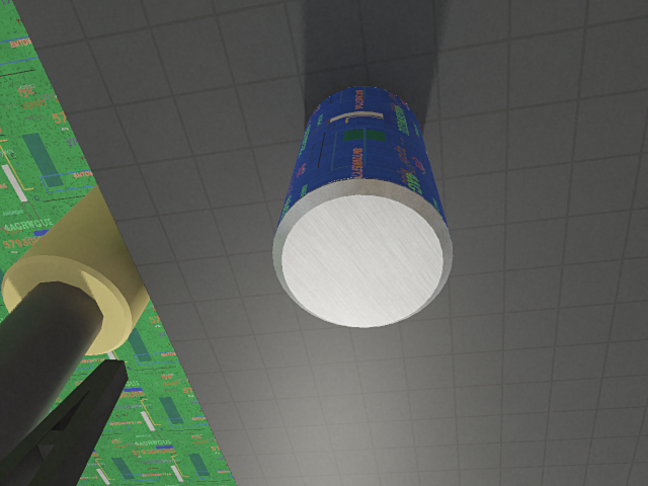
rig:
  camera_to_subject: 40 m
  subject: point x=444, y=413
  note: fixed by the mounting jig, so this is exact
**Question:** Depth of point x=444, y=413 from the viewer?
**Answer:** That 40 m doesn't fit this picture. I'd estimate 40 cm.

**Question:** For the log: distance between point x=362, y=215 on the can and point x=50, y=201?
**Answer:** about 148.5 cm

